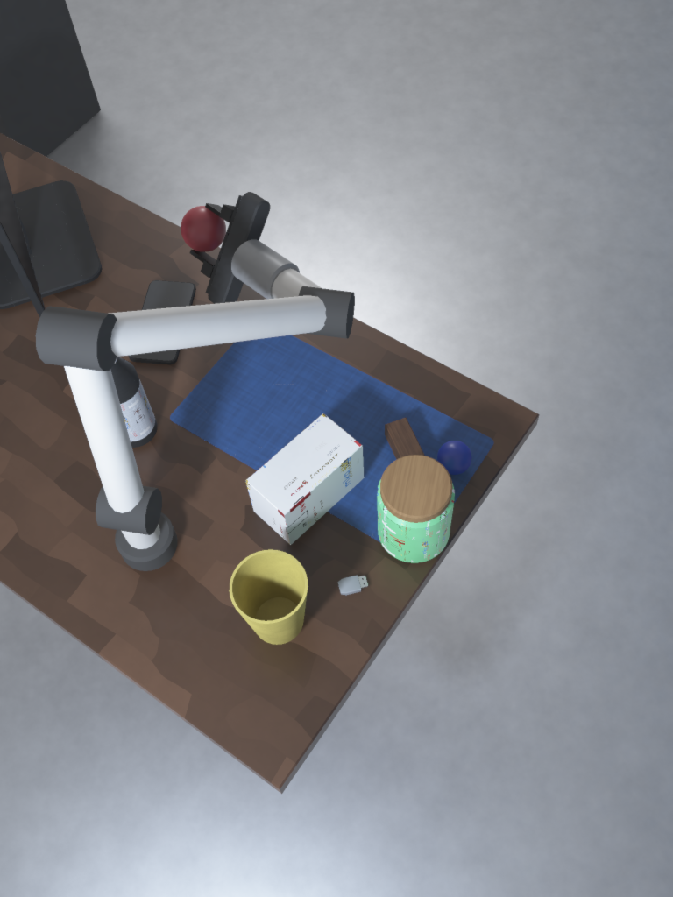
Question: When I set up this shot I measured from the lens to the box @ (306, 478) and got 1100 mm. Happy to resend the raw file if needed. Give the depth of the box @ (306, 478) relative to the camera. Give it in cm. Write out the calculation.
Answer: Distance from the camera = 110.0 cm, as given
Answer: 110.0 cm
